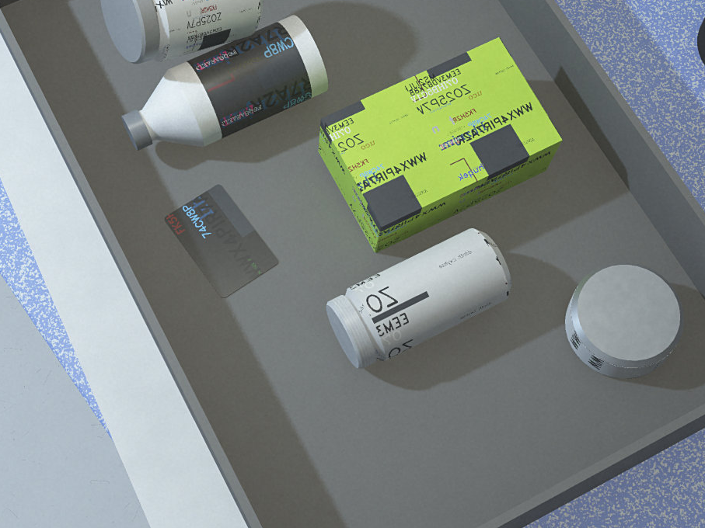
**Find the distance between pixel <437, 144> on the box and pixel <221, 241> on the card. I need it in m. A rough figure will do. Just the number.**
0.19

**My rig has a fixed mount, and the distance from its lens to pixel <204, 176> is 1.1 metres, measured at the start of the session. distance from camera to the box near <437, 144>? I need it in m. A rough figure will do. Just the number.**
1.03

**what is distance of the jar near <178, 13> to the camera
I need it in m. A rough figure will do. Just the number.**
1

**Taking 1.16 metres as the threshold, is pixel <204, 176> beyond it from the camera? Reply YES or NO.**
NO

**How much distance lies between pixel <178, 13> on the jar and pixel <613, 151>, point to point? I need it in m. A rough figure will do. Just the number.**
0.39

